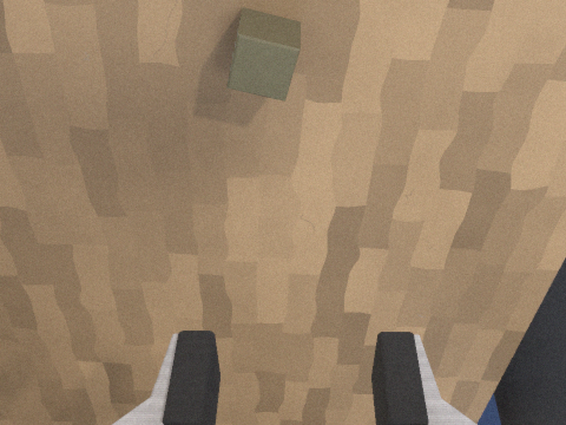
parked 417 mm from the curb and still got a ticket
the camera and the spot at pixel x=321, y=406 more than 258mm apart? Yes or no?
yes
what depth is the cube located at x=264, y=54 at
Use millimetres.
208mm
